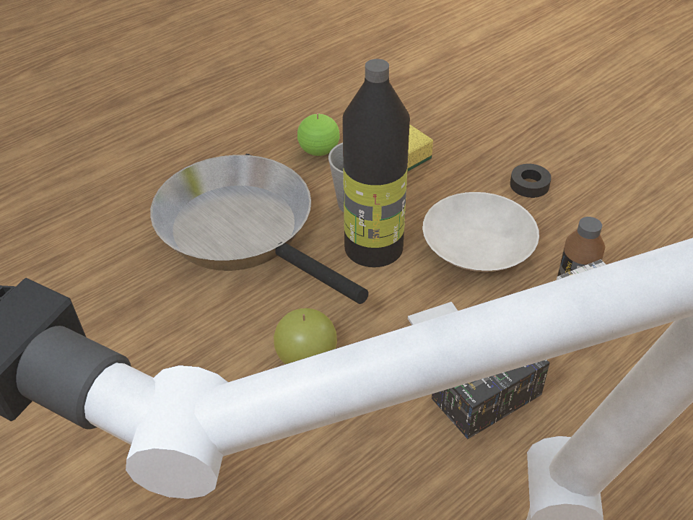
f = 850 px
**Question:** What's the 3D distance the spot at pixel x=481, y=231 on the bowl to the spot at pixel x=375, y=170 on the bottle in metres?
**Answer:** 0.252 m

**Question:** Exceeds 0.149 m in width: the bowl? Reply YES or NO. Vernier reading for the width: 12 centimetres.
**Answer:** NO

